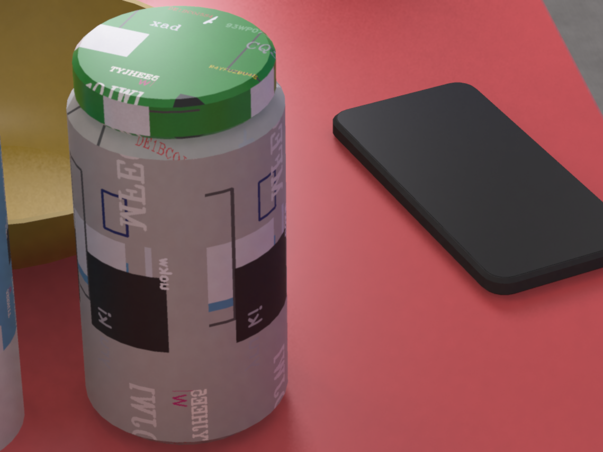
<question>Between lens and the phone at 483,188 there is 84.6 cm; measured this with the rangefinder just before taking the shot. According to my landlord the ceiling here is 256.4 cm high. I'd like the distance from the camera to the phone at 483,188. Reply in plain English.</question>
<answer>No need to estimate: it's 84.6 cm.</answer>
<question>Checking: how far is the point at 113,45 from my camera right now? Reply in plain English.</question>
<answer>The depth is 68.9 cm.</answer>
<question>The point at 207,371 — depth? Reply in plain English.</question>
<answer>Depth: 71.2 cm.</answer>
